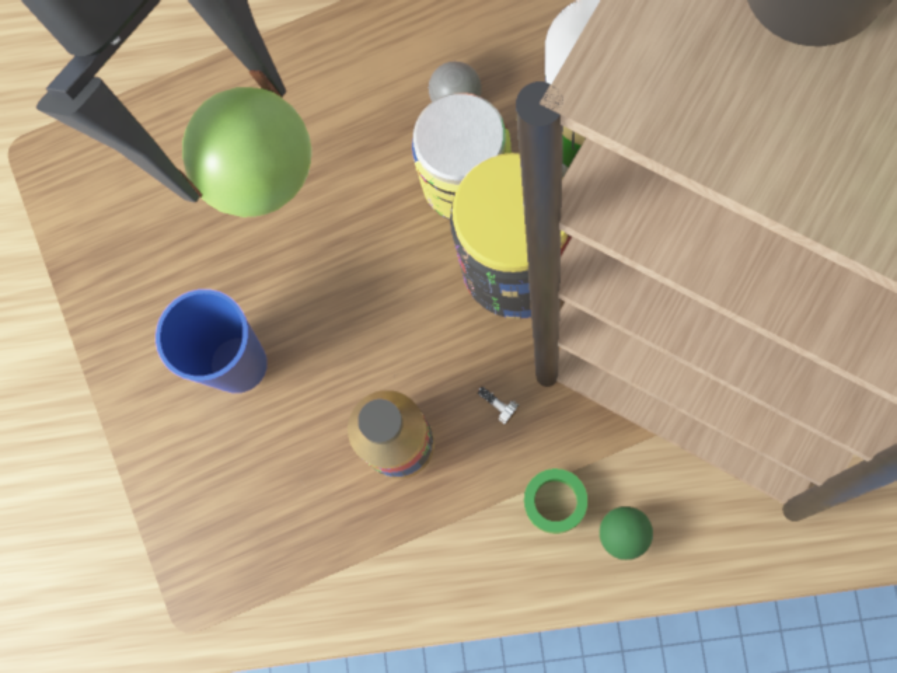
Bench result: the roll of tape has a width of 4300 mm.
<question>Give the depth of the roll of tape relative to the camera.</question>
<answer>958 mm</answer>
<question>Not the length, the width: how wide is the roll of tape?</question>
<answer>It looks closer to 46 mm, so I'd double-check that 4300 mm.</answer>
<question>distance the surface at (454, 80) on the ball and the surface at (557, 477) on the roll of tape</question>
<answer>321 mm</answer>
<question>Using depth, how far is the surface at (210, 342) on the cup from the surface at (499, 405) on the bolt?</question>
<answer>231 mm</answer>
